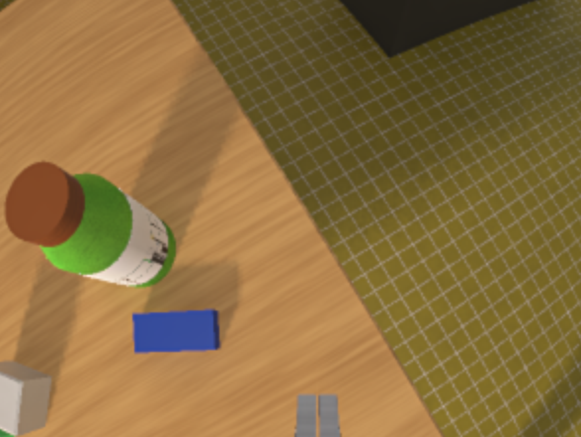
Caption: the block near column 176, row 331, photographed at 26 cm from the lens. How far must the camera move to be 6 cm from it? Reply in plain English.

It works out to 20 cm.

